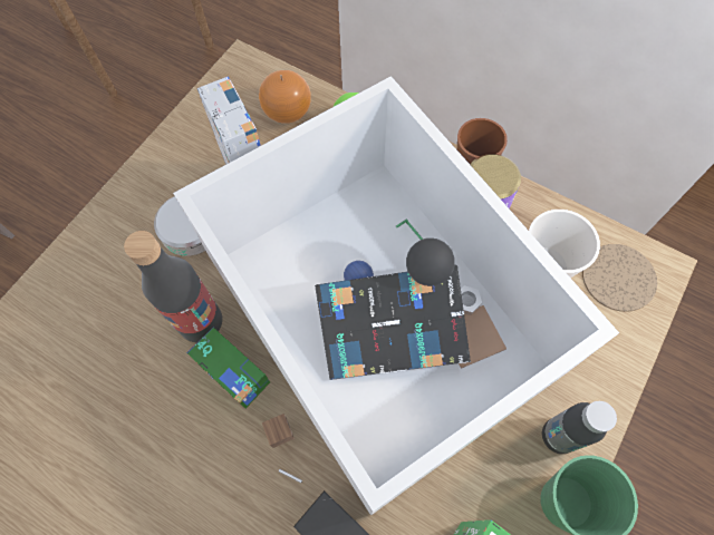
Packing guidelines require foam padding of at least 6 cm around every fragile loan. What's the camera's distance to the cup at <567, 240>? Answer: ~79 cm.
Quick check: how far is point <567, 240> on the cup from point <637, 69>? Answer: ~41 cm.
